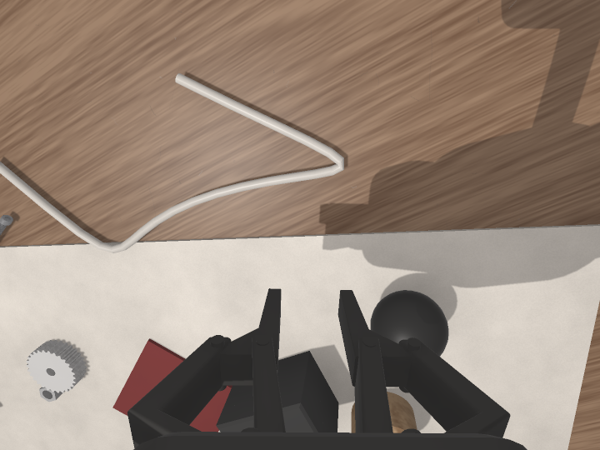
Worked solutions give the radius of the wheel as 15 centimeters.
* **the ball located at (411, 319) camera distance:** 17 centimeters
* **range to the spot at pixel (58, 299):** 24 centimeters
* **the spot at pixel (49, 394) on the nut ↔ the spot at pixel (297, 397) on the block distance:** 21 centimeters
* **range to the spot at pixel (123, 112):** 19 centimeters
